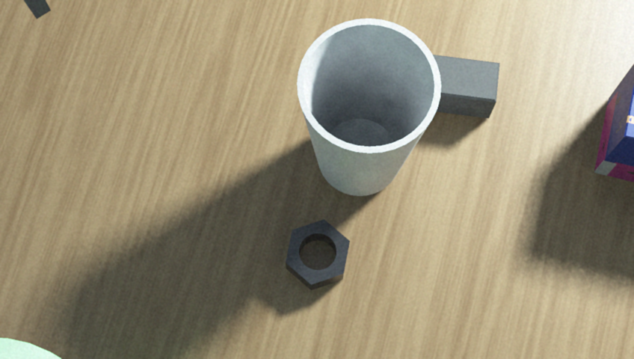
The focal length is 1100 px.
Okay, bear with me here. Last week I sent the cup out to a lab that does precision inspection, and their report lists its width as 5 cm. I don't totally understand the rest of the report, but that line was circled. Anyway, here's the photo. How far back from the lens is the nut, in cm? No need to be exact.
45 cm.

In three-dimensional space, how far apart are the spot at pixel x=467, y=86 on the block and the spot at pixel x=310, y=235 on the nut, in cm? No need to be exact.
9 cm.

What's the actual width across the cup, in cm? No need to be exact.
5 cm.

